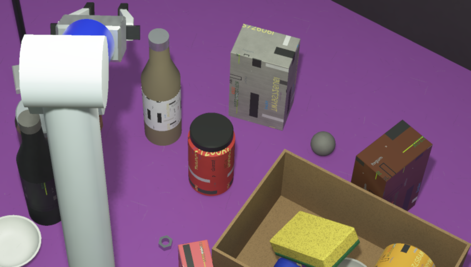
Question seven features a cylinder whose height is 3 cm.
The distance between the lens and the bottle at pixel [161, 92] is 162 cm.
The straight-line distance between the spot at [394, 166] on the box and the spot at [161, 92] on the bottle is 37 cm.
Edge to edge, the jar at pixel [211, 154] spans 7 cm.
